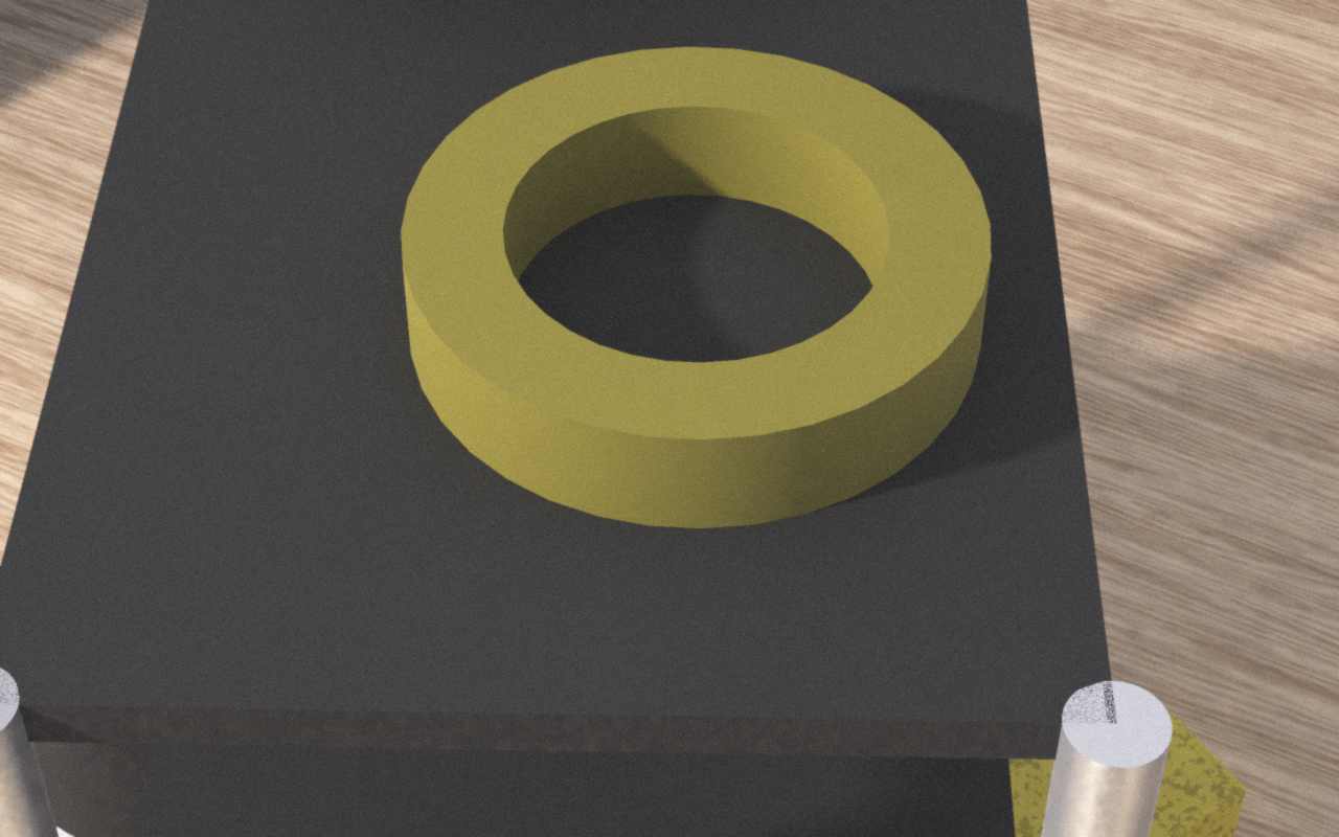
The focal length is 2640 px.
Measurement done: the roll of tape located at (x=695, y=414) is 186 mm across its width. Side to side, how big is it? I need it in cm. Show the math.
Actual size ≈ 18.6 cm (given)
There's nothing to calculate: the width is 18.6 cm.
